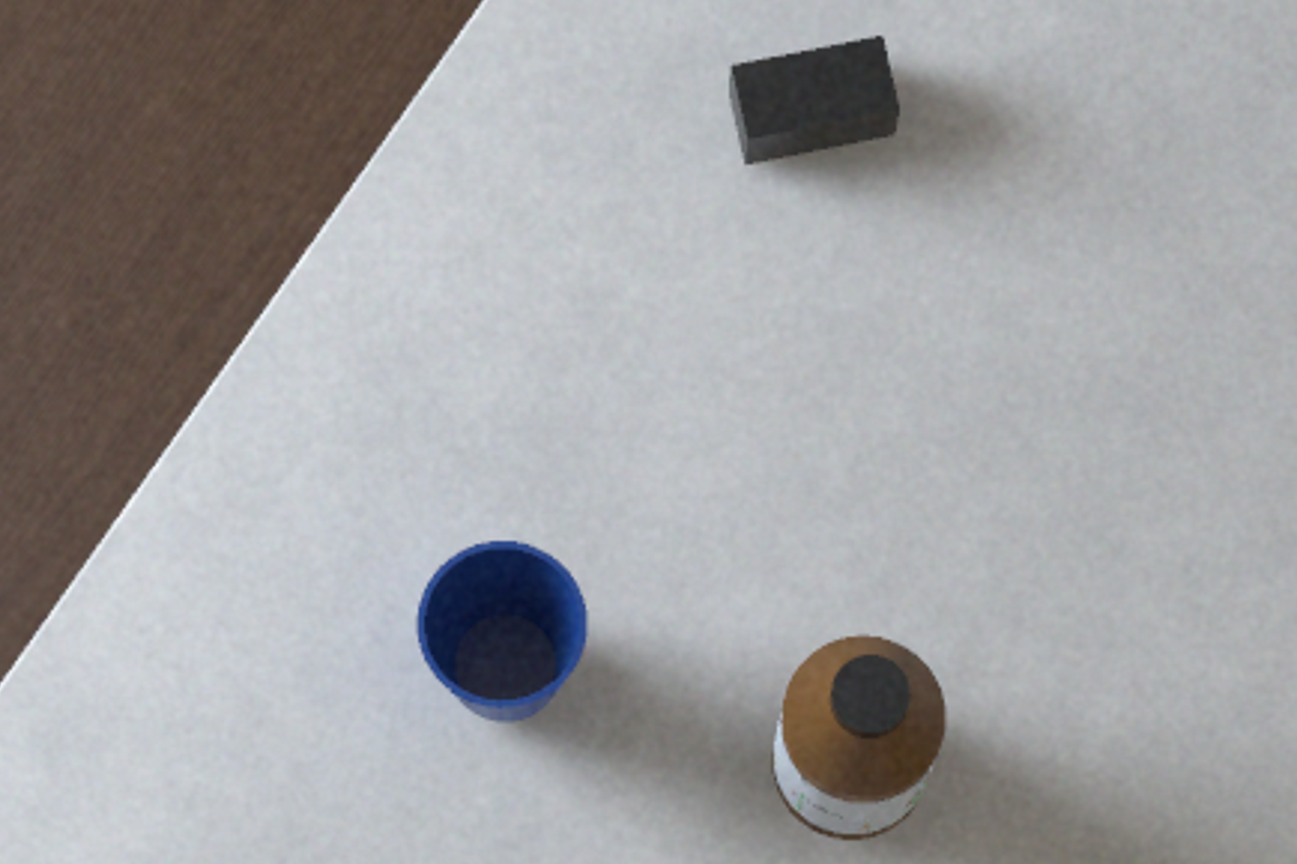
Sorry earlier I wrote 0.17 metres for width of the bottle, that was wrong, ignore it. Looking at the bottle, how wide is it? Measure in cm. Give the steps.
Distance ≈ 191.3 cm
Edges: (782, 712), (932, 763)
Span in the image = sqrt((932 - 782)^2 + (763 - 712)^2) = 158 px
Focal length ≈ 4980 px
Real span = distance * span in the image / focal length = 191.3 * 158 / 4980 = 6.1 cm
